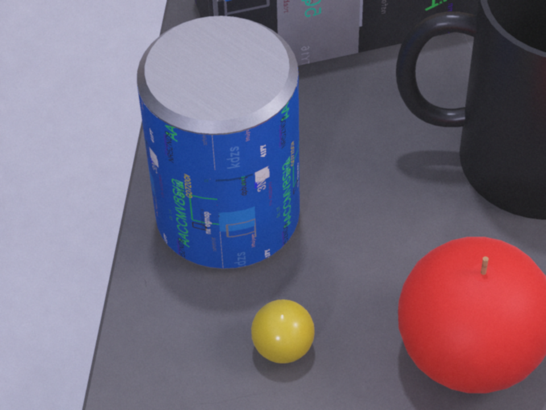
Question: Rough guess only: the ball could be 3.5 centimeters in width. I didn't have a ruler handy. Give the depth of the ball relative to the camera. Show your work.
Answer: Physical size ≈ 2.9 cm
Edge pixels: (251, 331), (314, 331)
Size in pixels = 314 - 251 = 63 px
Focal length ≈ 1400 px
Distance from the camera = focal length × physical size / size in pixels = 1400 × 2.9 / 63 = 64.4 cm
